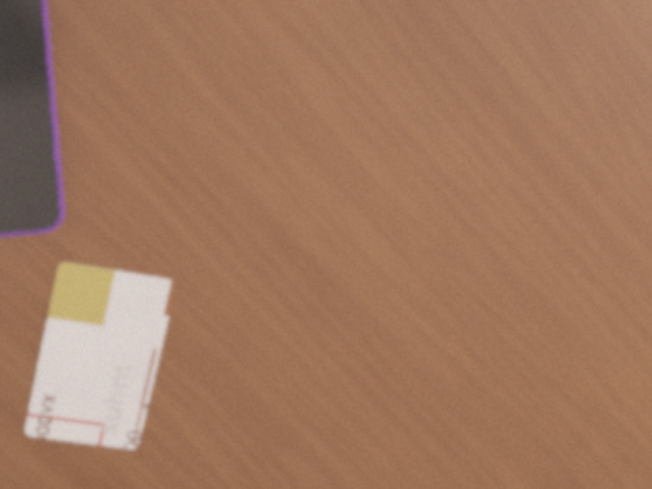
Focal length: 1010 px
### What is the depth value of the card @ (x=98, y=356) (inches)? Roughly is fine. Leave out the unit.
18

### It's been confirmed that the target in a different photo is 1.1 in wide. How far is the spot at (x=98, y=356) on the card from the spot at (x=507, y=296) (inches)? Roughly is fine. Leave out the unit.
8

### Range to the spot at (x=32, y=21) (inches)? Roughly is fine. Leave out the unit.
15

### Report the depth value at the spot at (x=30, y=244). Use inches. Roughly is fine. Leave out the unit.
17

